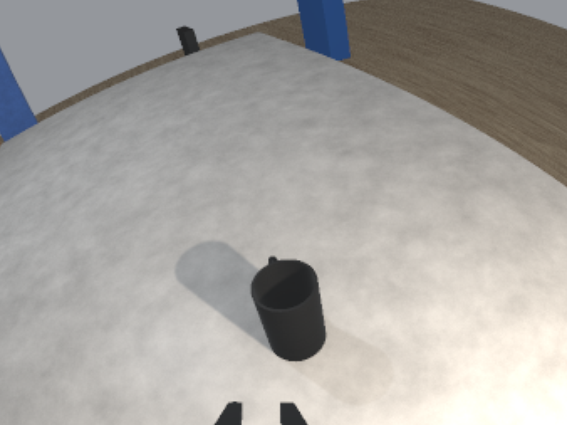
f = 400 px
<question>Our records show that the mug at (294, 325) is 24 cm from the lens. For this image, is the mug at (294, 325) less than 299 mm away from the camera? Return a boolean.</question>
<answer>True</answer>
